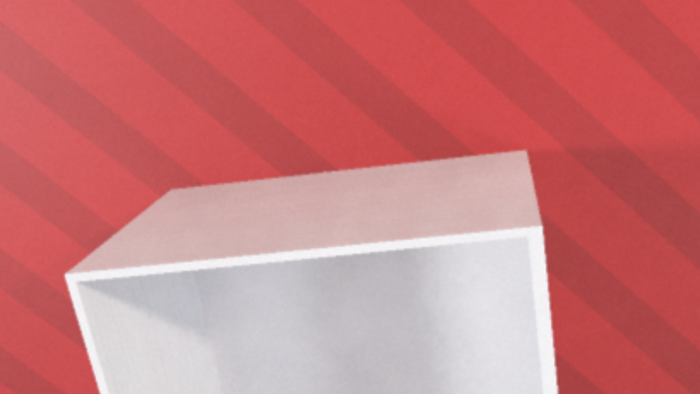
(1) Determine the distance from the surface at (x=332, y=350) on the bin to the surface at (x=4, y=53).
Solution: 137 millimetres
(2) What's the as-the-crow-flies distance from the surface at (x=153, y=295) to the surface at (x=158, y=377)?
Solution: 23 millimetres
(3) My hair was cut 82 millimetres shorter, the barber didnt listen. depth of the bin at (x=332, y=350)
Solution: 264 millimetres
